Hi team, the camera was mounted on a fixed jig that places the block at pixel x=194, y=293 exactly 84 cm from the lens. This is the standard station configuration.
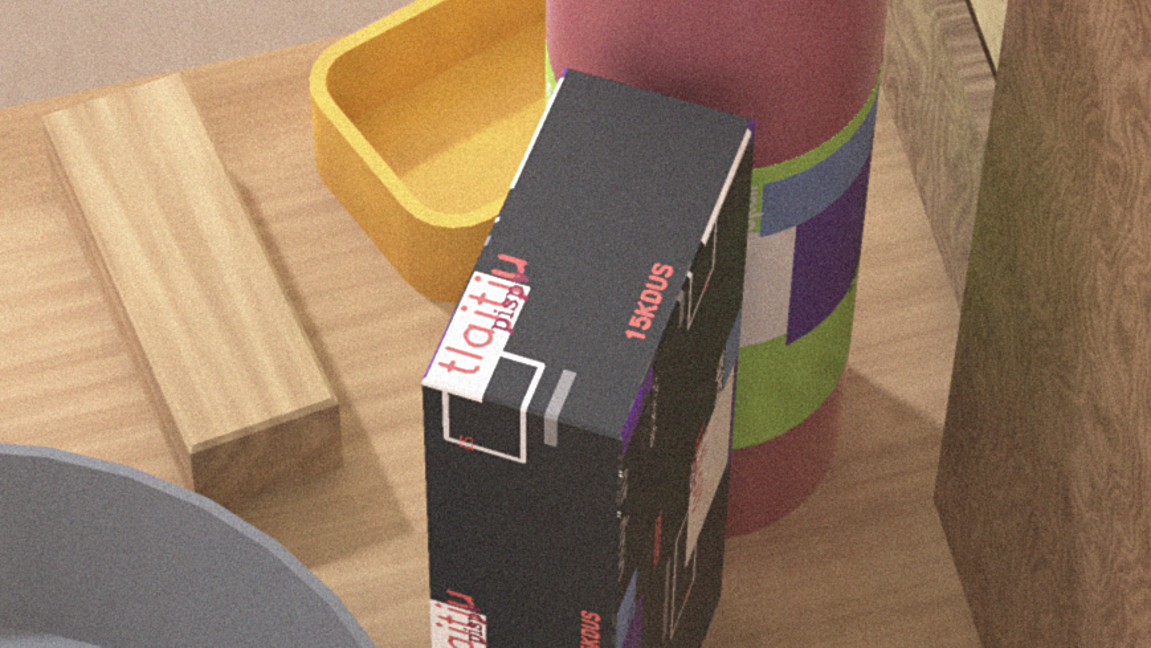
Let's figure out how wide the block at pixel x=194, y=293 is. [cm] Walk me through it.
Distance = 84.0 cm (your figure)
Edges: (115, 325), (269, 258)
Apparent size = √((269 - 115)² + (325 - 258)²) = 168 px
Focal length ≈ 3890 px
Physical size = distance · apparent size / focal length = 84.0 · 168 / 3890 = 3.6 cm
